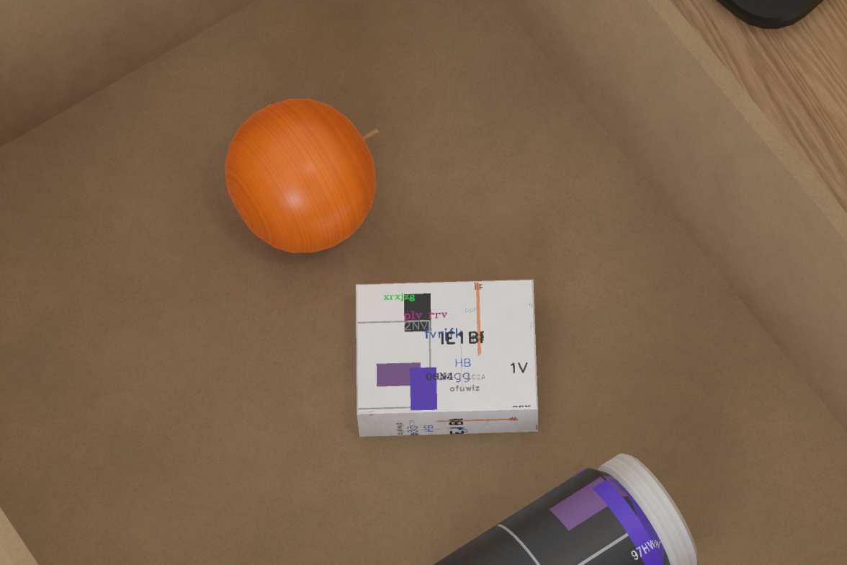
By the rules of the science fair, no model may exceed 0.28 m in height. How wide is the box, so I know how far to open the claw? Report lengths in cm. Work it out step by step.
Depth ≈ 163.3 cm
Edge pixels: (356, 360), (535, 355)
Size in the image = √((535 − 356)² + (360 − 355)²) = 179 px
Focal length ≈ 3320 px
Real size = depth × size in the image ÷ focal length = 163.3 × 179 ÷ 3320 = 8.8 cm
